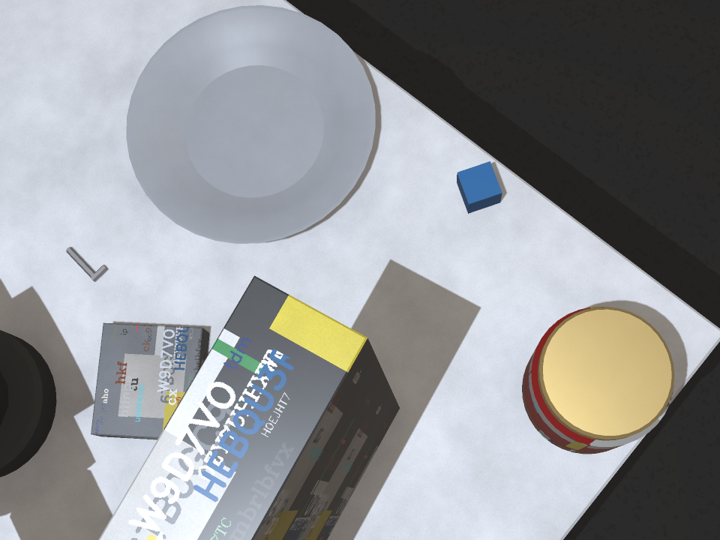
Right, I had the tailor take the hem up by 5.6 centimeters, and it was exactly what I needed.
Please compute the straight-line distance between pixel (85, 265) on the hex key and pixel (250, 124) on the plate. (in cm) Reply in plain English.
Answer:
The vector from pixel (85, 265) on the hex key to pixel (250, 124) on the plate has a length of 16.2 centimeters.
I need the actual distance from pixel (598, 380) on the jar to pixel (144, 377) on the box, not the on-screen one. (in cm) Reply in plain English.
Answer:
The distance from pixel (598, 380) on the jar to pixel (144, 377) on the box is 31.3 centimeters.
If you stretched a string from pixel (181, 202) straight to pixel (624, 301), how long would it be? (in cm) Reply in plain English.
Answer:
The straight-line distance between pixel (181, 202) and pixel (624, 301) is 32.7 centimeters.
